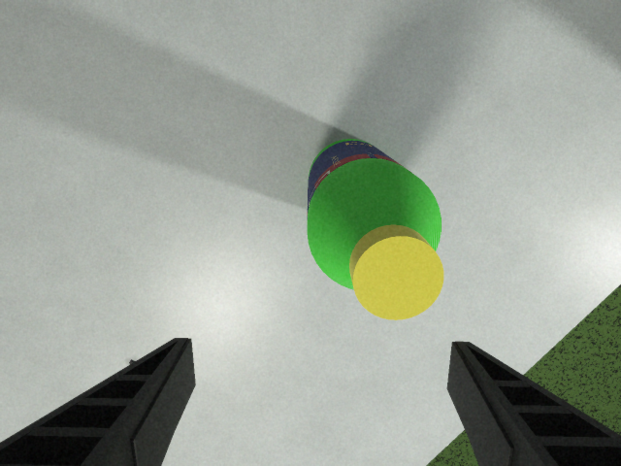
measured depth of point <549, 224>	32.1 centimetres.
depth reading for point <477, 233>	32.3 centimetres.
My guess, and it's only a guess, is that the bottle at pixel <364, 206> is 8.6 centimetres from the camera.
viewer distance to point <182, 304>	34 centimetres.
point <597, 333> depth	104.7 centimetres.
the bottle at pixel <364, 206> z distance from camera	16.4 centimetres.
